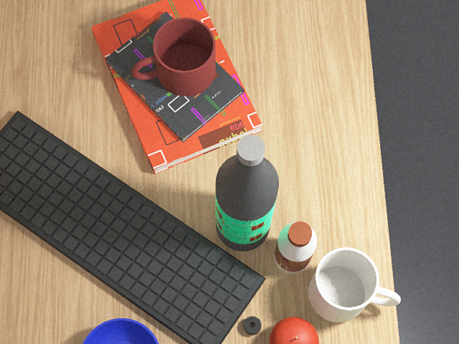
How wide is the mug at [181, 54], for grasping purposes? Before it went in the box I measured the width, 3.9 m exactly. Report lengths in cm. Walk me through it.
3.9 m can't be right, so I'll go by the picture.
Depth ~ 117.1 cm
Opposite edges: (153, 43), (215, 69)
Span in pixels = sqrt((215 - 153)**2 + (69 - 43)**2) = 67 px
Focal length ~ 840 px
Real span = depth * span in pixels / focal length = 117.1 * 67 / 840 = 9.3 cm
